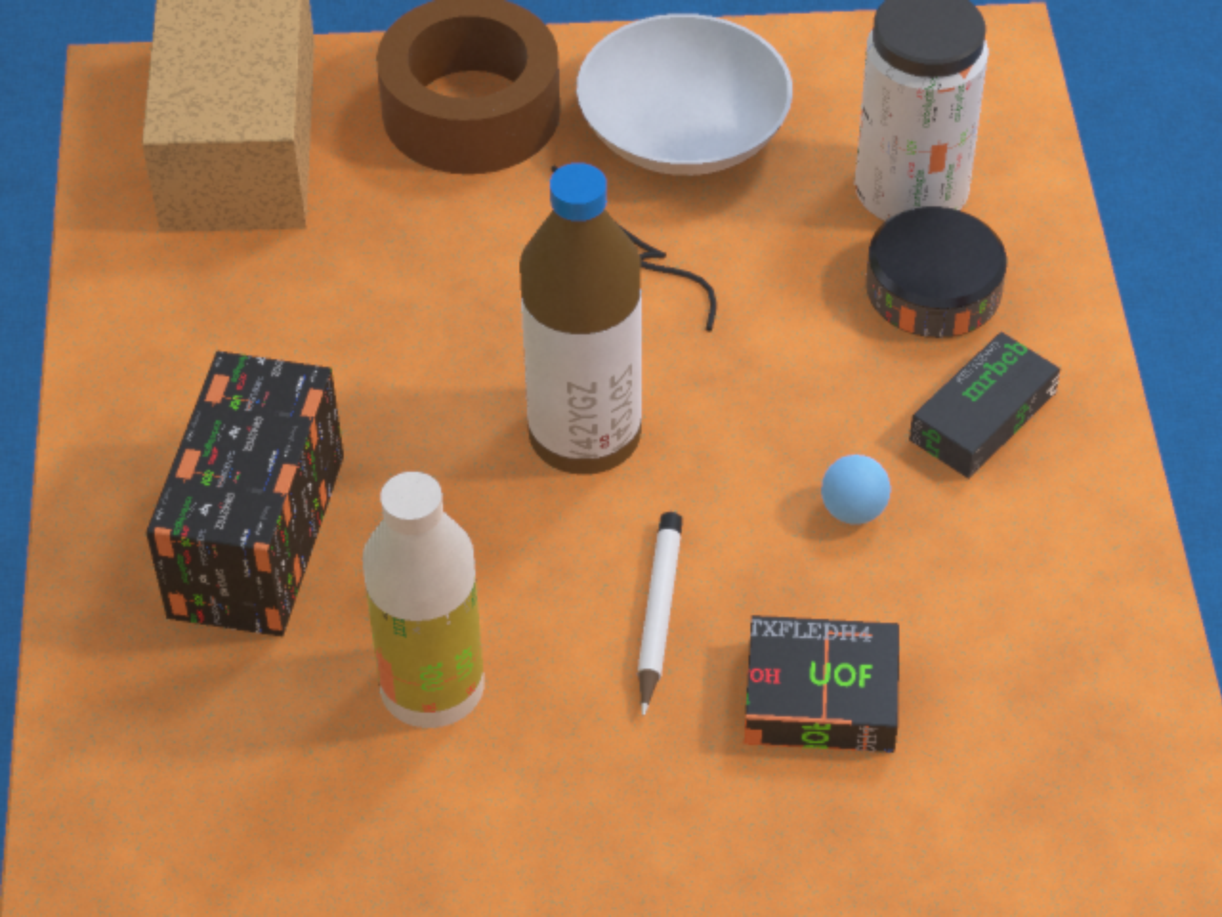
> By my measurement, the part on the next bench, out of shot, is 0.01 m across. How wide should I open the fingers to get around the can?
It measures about 0.08 m.
